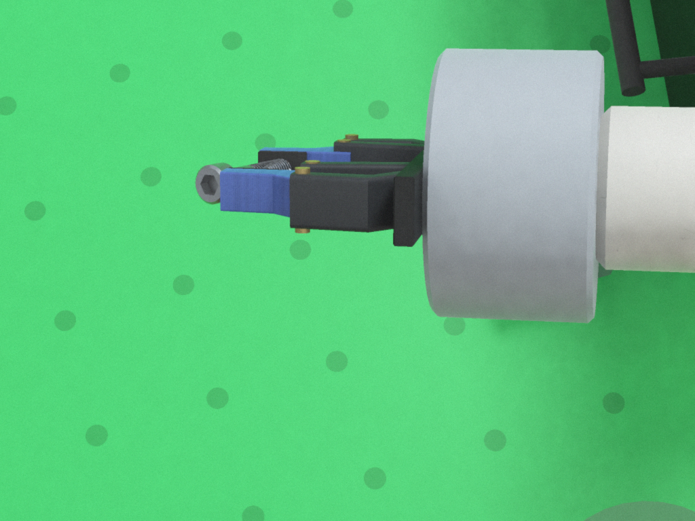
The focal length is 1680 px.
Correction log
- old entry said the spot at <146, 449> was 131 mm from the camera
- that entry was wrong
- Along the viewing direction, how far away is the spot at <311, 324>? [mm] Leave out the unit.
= 790
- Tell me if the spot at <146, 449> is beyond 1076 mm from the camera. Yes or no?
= no
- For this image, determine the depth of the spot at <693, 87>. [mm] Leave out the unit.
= 763
